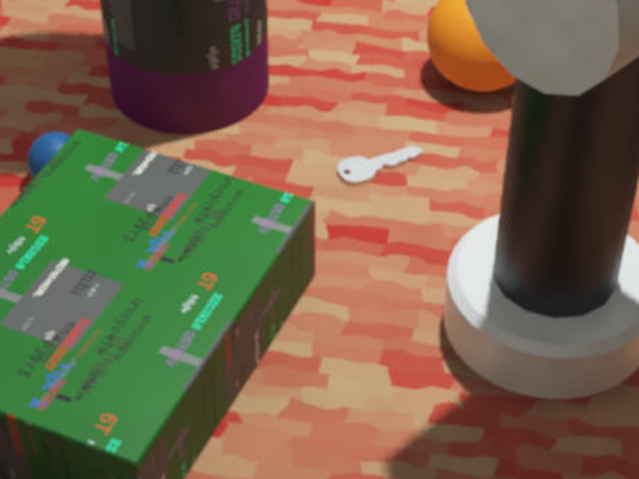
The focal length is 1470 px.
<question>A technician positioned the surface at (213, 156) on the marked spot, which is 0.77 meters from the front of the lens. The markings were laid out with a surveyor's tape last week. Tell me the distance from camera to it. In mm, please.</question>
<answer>From what you told me, 770 millimetres.</answer>
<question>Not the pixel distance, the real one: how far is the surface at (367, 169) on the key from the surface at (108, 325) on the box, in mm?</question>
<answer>I get 196 millimetres.</answer>
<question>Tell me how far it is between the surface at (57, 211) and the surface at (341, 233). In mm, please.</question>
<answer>Straight line: 144 millimetres.</answer>
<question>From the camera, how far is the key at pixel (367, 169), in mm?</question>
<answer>The camera is 758 millimetres from the key at pixel (367, 169).</answer>
